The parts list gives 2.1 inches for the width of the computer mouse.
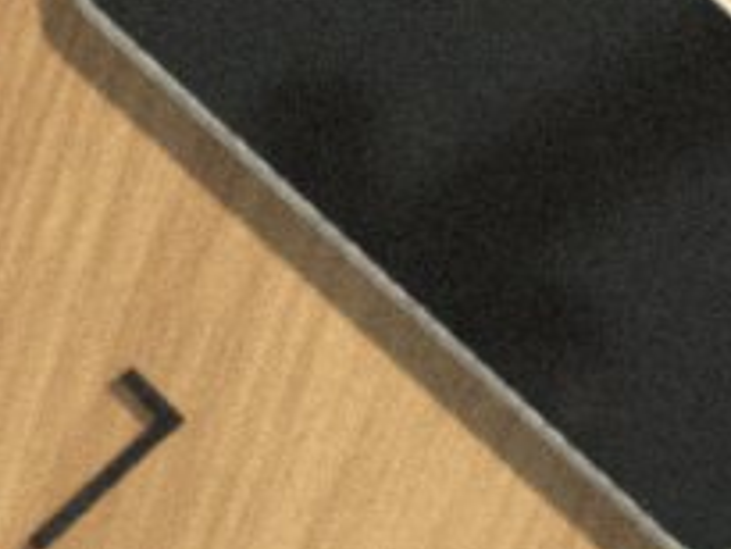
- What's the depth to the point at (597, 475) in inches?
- ~7.9 inches
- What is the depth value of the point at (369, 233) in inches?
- ~7.7 inches
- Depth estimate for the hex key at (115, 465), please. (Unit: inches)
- ~8 inches
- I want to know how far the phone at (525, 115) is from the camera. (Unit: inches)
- ~7.7 inches
